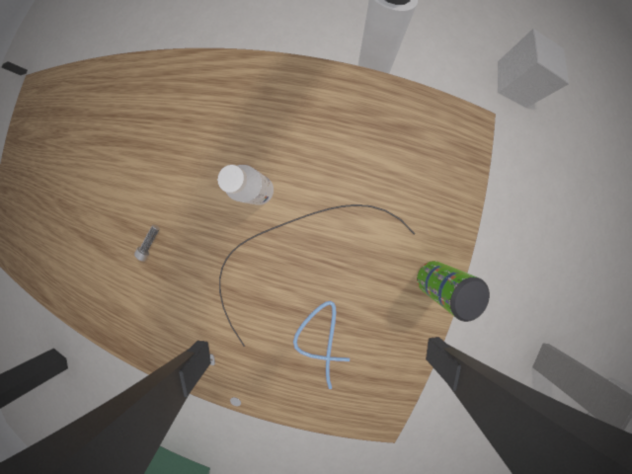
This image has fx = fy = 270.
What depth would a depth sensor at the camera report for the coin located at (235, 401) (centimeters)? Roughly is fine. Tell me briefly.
Estimated at 43cm.
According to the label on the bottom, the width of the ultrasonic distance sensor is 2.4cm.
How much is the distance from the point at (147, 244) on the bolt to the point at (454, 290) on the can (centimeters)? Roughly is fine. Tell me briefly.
About 46cm.
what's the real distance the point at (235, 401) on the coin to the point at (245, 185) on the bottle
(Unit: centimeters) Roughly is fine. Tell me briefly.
Around 39cm, point to point.
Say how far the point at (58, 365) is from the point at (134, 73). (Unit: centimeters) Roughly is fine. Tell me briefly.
approx 215cm
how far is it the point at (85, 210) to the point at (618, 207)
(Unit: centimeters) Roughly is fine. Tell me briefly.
It comes to 264cm.
